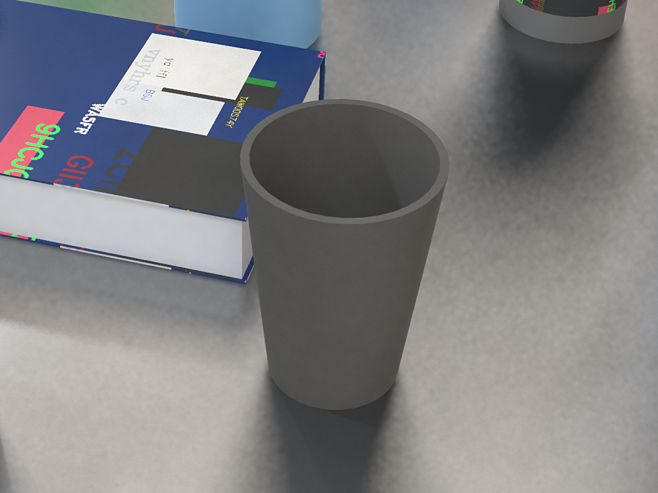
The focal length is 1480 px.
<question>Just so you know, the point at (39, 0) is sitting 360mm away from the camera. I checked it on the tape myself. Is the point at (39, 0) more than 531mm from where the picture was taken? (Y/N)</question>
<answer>N</answer>
